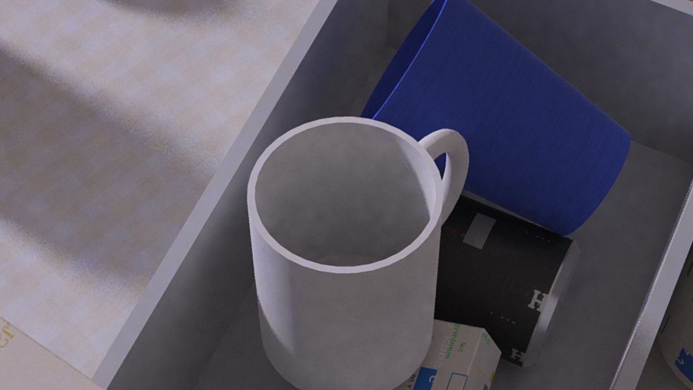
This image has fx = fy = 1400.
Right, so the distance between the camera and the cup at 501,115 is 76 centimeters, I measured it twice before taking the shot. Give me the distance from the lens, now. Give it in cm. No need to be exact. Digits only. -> 76
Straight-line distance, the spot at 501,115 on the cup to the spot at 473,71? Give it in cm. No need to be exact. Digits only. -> 3
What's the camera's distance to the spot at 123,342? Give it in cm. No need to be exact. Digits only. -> 69
